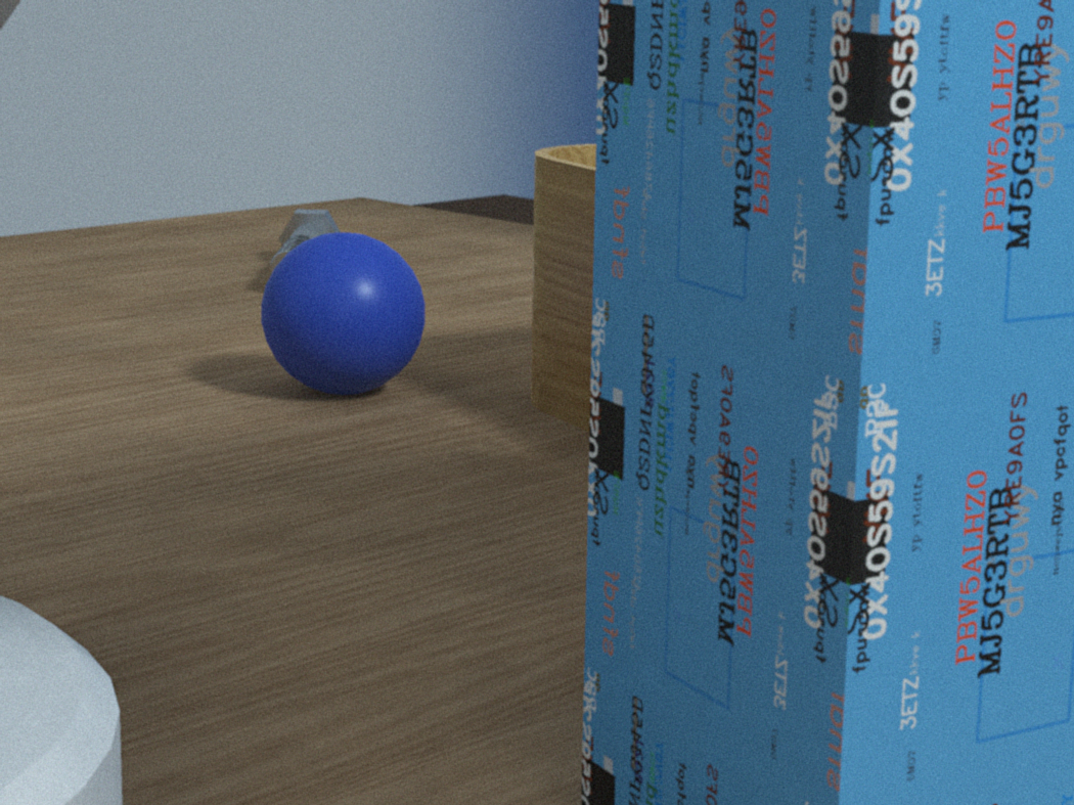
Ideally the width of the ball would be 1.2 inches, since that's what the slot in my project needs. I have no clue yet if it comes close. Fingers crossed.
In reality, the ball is 1.6 inches wide.
